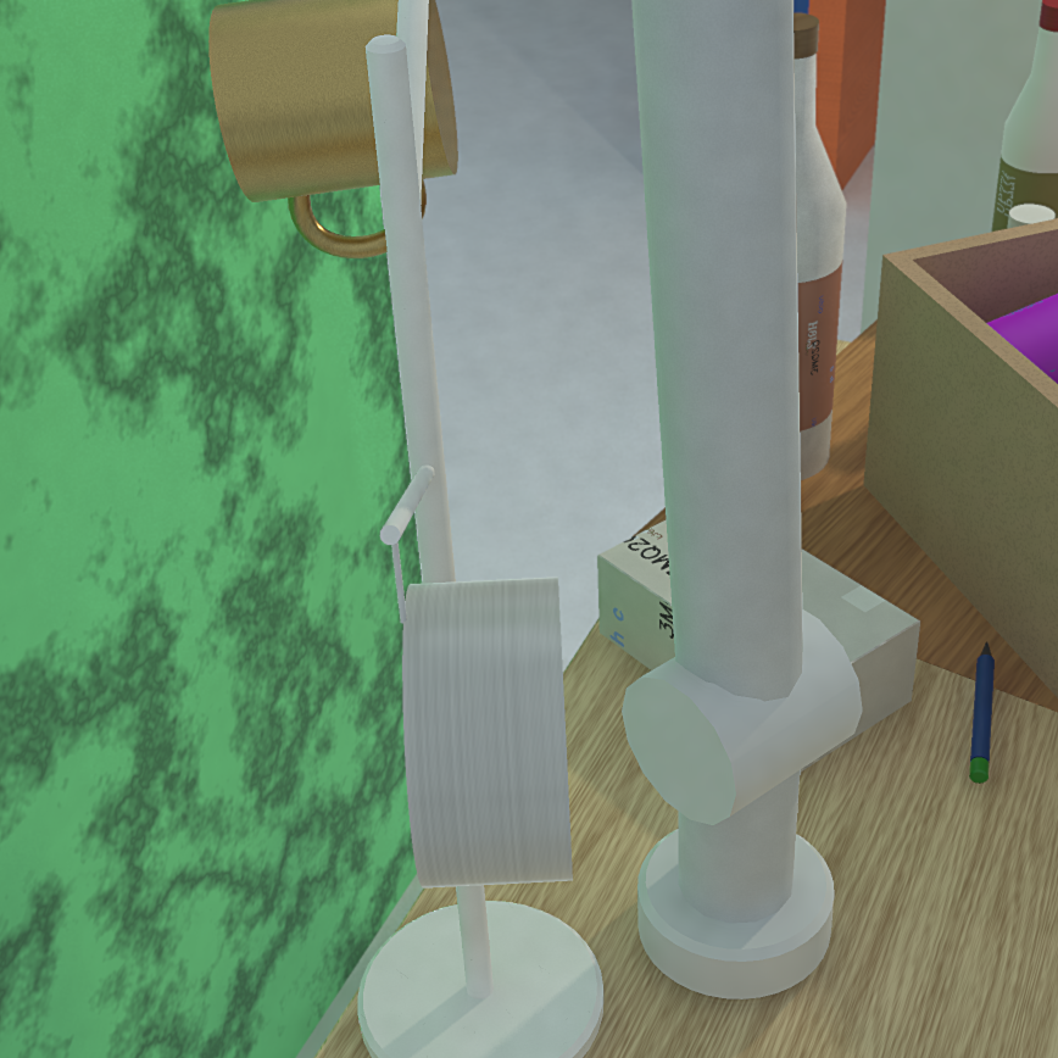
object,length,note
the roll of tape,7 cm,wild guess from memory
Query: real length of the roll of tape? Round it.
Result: Approximately 9 cm
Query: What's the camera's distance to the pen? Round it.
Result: Approximately 97 cm
